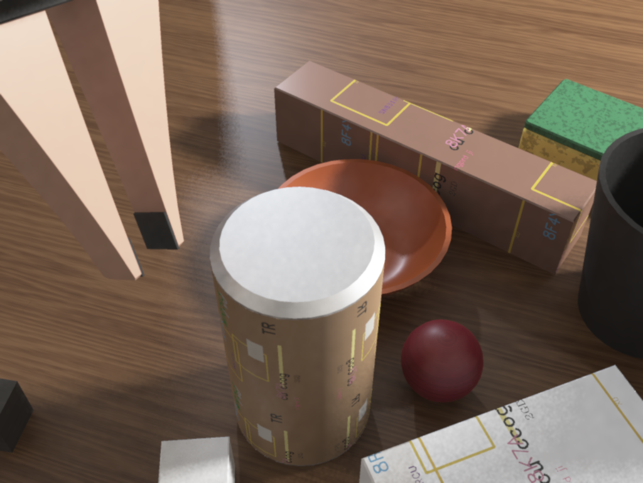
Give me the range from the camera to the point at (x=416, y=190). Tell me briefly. 438 millimetres or so.
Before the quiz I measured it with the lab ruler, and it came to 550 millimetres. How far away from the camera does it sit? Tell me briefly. Depth: 550 millimetres.
